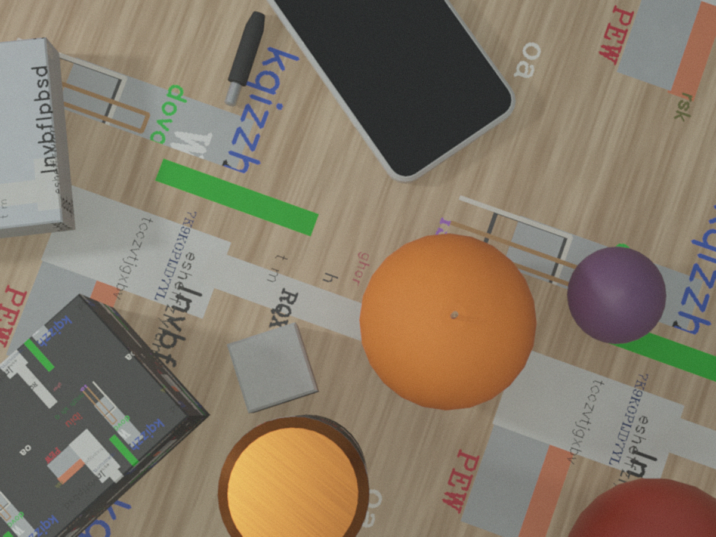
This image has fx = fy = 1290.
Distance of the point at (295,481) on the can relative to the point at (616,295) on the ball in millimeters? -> approximately 176 mm
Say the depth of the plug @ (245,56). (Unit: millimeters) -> approximately 590 mm
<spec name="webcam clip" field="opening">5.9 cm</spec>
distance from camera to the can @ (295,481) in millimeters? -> approximately 446 mm
